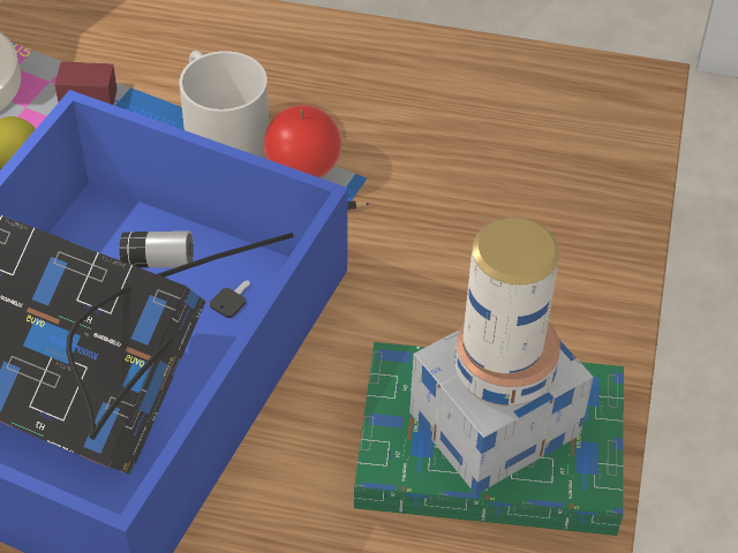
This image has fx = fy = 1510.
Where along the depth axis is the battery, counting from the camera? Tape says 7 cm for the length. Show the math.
True size ≈ 7.0 cm (given)
Endpoints: (119, 250), (193, 250)
Size in pixels = 193 - 119 = 74 px
Distance = focal length · true size / size in pixels = 1510 · 7.0 / 74 = 142.8 cm
